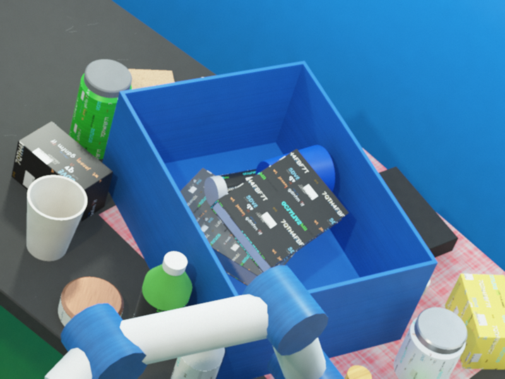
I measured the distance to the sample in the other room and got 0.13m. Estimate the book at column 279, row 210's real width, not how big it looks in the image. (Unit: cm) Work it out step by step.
Depth ≈ 227.6 cm
Edges: (255, 175), (304, 245)
Apparent size = √((304 − 255)² + (245 − 175)²) = 85 px
Focal length ≈ 1660 px
Physical size = depth × apparent size ÷ focal length = 227.6 × 85 ÷ 1660 = 11.7 cm
